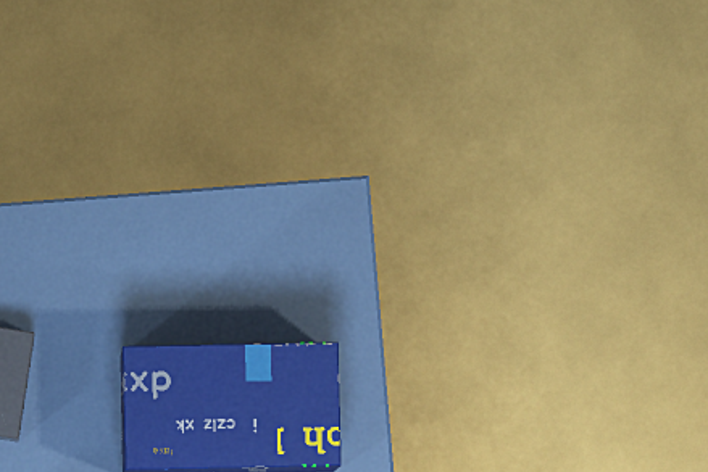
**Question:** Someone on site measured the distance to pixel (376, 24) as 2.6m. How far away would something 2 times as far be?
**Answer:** 5.2m

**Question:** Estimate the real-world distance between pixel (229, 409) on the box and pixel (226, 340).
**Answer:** about 0.07m

